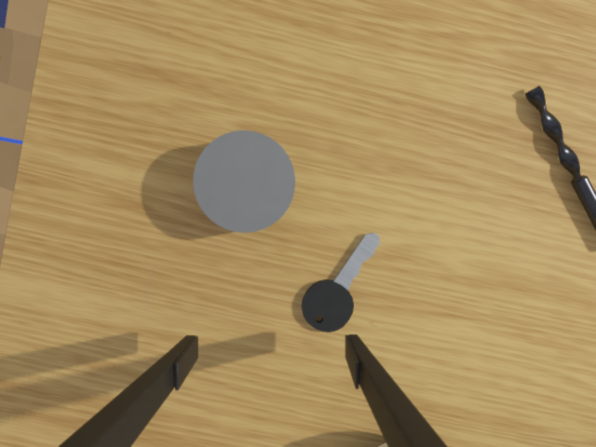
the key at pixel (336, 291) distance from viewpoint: 183 millimeters.
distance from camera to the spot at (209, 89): 178 millimeters.
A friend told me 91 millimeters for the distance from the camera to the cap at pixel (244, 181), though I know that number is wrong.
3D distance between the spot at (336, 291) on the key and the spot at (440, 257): 55 millimeters.
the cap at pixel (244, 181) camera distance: 161 millimeters.
